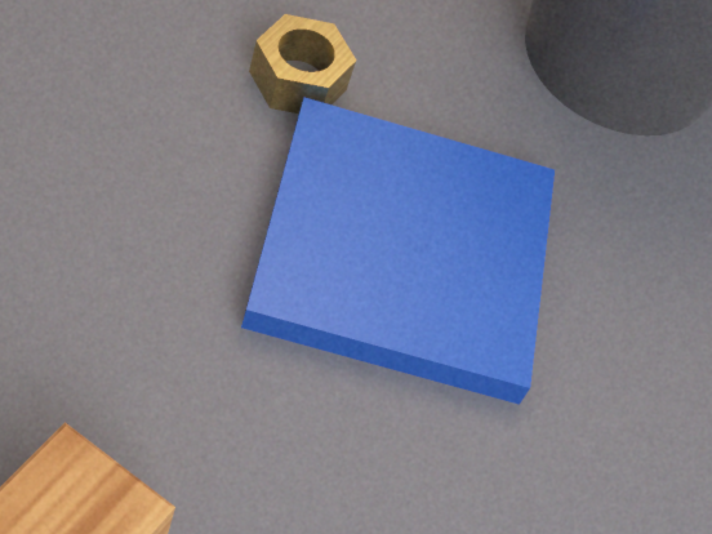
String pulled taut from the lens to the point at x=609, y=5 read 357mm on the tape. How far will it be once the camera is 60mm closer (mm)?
297
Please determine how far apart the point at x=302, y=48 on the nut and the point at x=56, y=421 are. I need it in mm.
131
